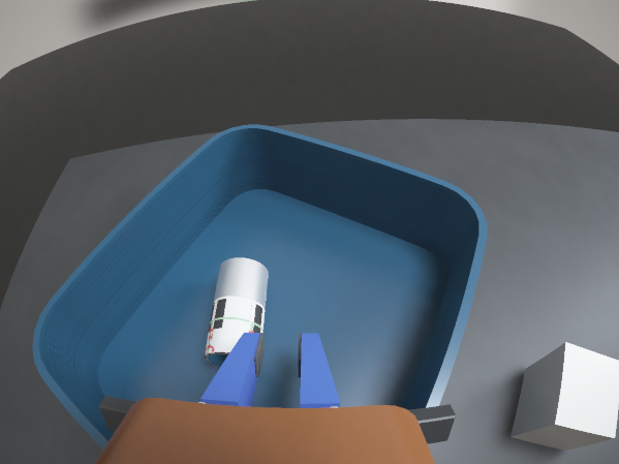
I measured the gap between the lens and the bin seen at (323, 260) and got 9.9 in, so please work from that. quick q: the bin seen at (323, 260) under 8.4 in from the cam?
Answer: no
